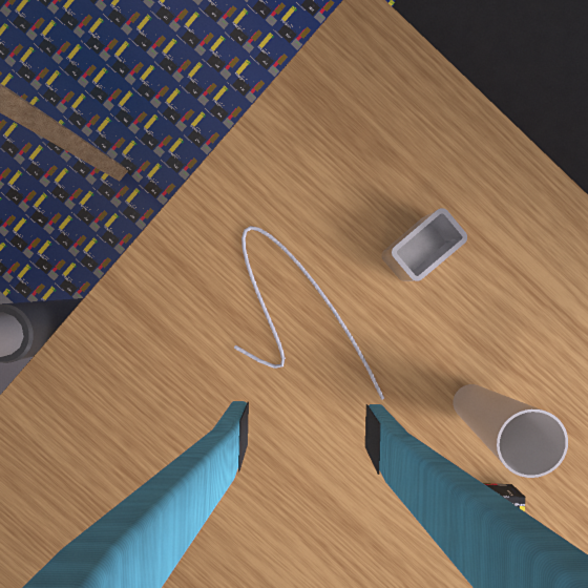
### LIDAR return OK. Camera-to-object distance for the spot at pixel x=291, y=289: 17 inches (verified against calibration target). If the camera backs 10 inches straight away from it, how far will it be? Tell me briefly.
That comes to 27 inches.

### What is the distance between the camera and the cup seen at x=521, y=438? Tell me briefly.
Depth: 14.6 inches.

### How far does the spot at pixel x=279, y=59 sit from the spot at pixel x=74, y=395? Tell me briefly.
It comes to 69 inches.

